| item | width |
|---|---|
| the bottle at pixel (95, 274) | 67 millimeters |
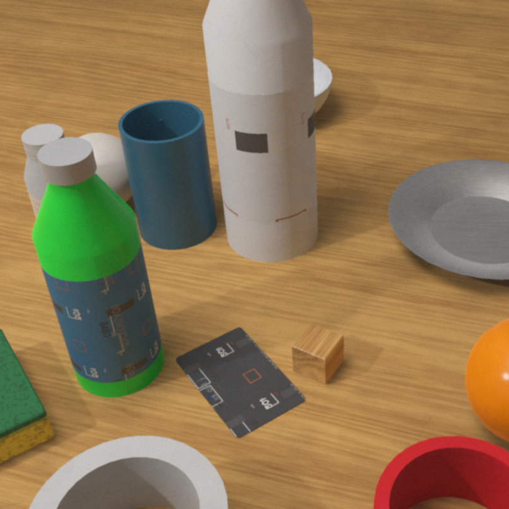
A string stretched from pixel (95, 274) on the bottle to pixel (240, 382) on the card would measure 149 millimeters.
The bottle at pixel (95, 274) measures 67 millimeters across.
